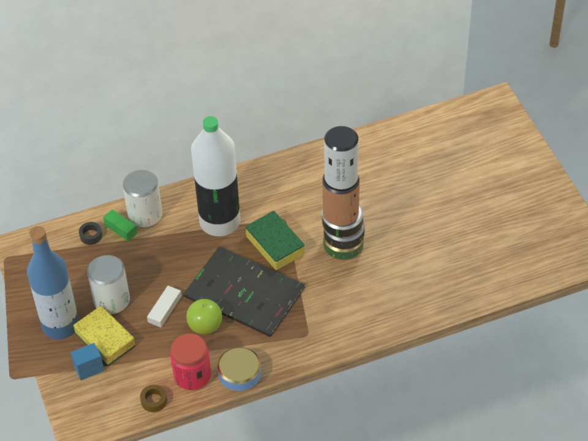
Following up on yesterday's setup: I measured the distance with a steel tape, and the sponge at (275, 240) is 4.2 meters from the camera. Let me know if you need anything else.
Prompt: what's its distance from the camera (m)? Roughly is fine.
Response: 4.2

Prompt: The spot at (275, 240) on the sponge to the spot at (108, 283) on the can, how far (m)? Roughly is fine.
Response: 0.5

